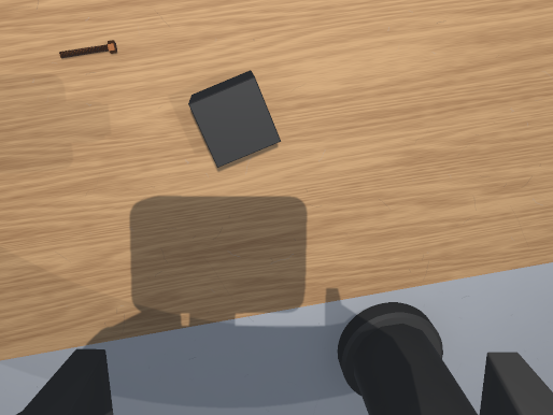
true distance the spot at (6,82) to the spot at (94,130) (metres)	0.066
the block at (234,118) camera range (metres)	0.36
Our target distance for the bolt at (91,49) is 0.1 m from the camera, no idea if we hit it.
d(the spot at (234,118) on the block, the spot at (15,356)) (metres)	0.277
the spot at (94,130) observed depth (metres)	0.4
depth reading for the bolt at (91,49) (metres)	0.376
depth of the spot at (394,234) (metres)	0.453
